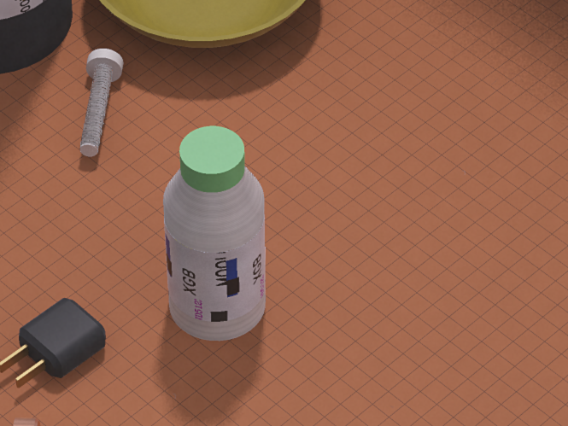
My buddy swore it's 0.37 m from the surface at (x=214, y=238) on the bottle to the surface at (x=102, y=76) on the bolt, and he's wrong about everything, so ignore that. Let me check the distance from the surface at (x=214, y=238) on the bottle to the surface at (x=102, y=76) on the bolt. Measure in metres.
0.19
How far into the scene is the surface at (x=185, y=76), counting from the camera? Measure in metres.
1.43
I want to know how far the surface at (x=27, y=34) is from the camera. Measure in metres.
1.41
